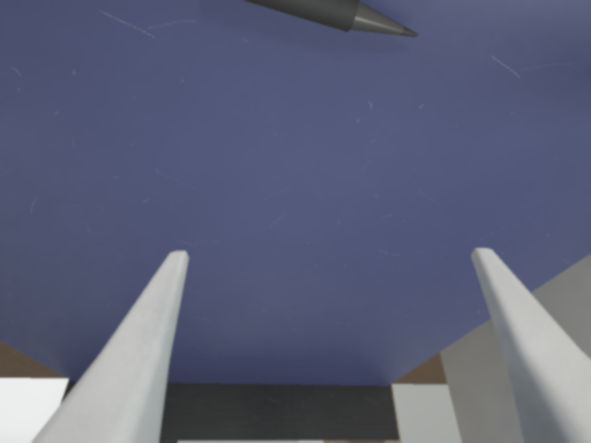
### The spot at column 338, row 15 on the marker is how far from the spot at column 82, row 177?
About 27.2 cm.

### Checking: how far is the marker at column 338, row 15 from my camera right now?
About 20 cm.

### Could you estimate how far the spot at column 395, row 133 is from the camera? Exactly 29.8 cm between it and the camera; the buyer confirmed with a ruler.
29.8 cm.

